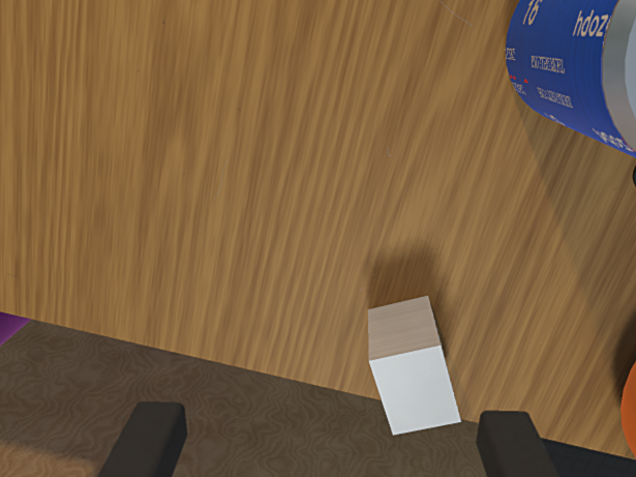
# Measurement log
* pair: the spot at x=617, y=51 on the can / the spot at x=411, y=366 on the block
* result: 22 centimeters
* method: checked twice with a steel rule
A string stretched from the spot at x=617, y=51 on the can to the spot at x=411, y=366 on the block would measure 22 centimeters.
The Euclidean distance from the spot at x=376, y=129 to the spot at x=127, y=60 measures 17 centimeters.
